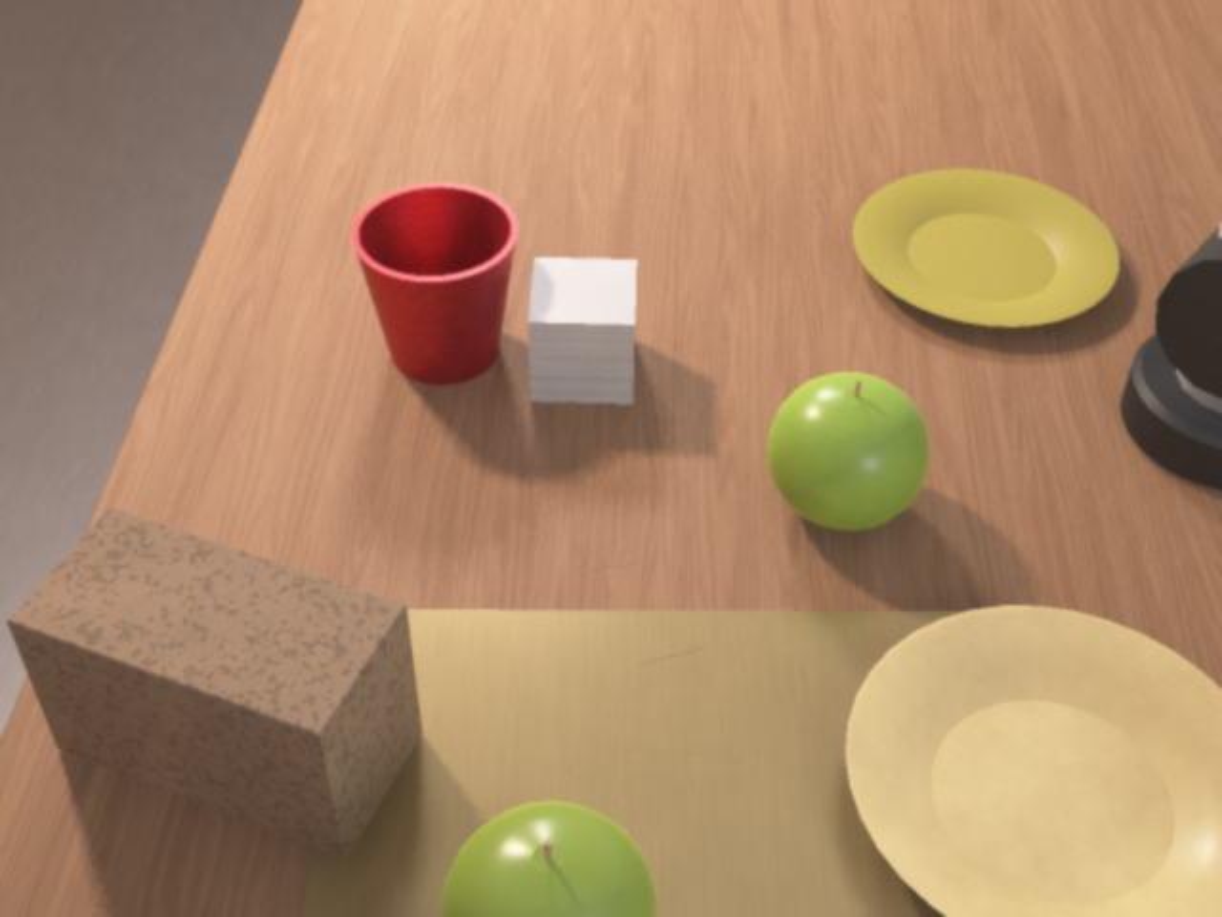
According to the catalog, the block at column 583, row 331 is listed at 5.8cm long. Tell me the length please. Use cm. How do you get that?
Real size = 5.8 cm (your figure)
No estimate is needed, so the answer is 5.8 cm.
